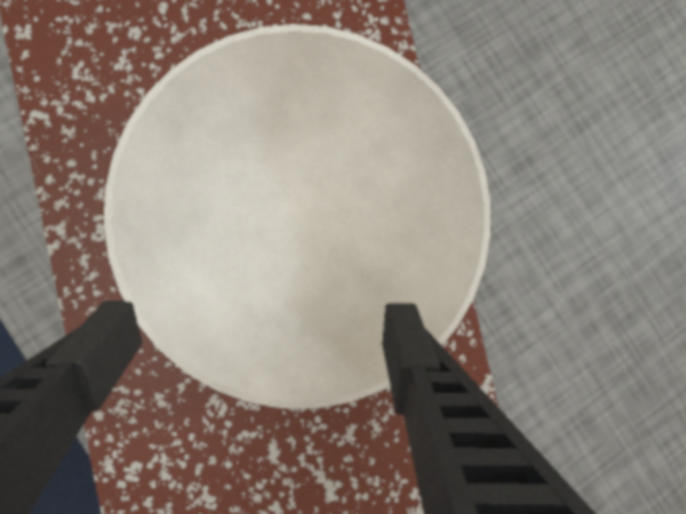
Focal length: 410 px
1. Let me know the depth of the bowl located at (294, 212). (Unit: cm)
About 23.6 cm.
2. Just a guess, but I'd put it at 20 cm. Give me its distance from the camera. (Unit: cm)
About 23.6 cm.
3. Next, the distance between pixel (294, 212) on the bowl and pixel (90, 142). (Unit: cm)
About 12.4 cm.
